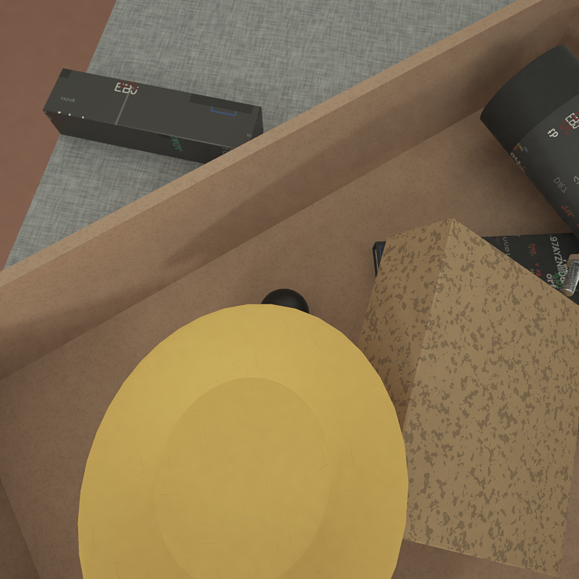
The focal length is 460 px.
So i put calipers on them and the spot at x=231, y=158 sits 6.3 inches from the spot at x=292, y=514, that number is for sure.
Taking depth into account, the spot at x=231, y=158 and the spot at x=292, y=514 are 6.3 inches apart.
